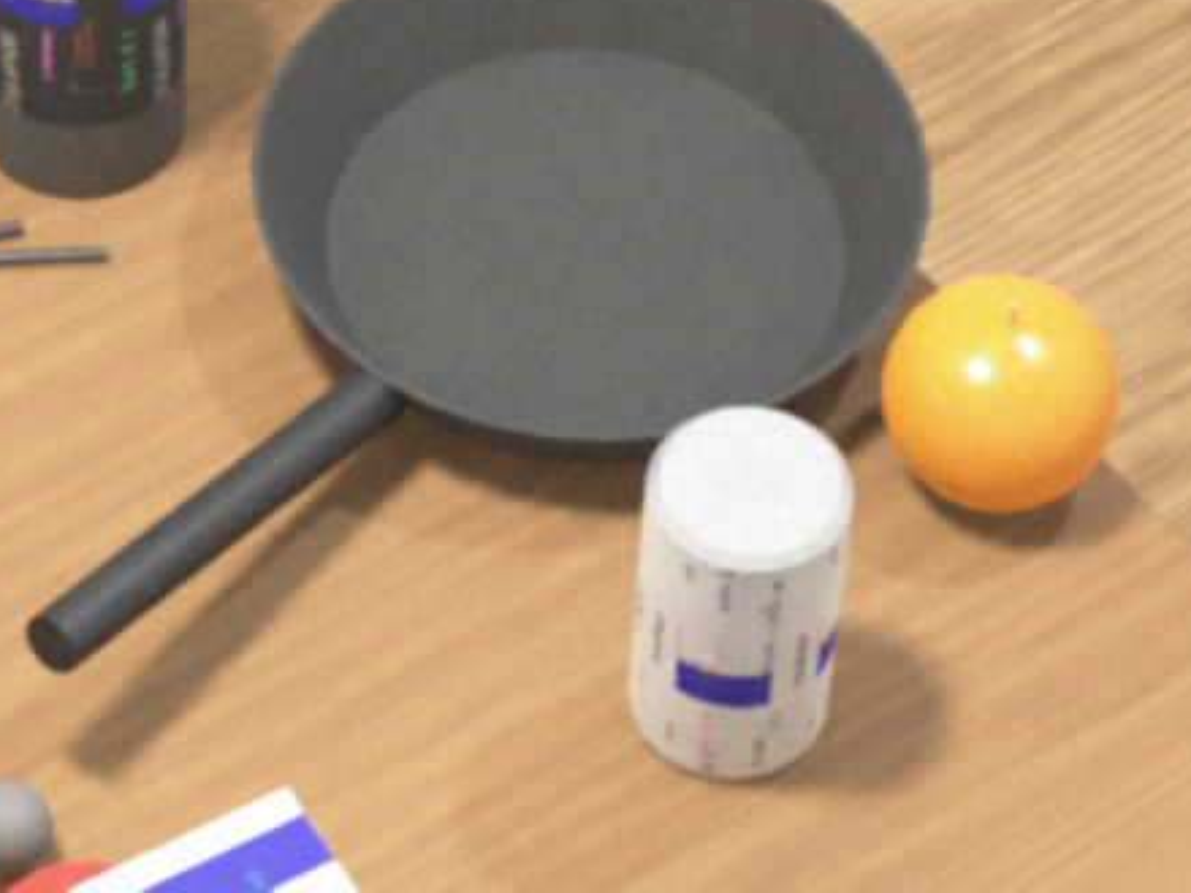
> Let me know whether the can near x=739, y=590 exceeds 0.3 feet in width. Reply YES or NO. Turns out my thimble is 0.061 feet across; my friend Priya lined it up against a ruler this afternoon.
NO.
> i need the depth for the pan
6.7 feet.
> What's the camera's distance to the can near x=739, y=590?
5.9 feet.
